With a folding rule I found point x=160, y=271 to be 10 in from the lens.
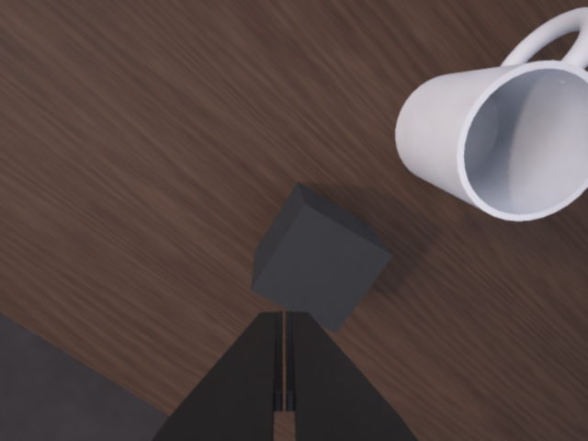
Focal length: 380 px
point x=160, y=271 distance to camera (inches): 10
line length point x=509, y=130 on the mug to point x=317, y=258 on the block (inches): 5
